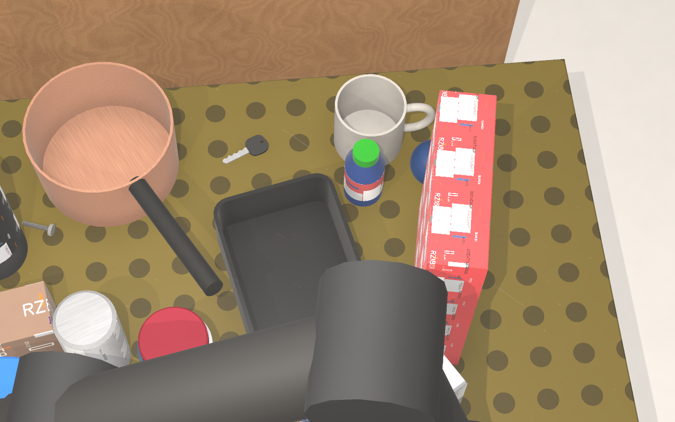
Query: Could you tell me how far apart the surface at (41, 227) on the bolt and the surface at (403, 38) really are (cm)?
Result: around 71 cm
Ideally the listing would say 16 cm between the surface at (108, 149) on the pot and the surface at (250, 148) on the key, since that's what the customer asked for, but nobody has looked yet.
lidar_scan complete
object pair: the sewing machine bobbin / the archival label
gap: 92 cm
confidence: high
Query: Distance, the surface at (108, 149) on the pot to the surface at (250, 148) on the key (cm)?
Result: around 17 cm
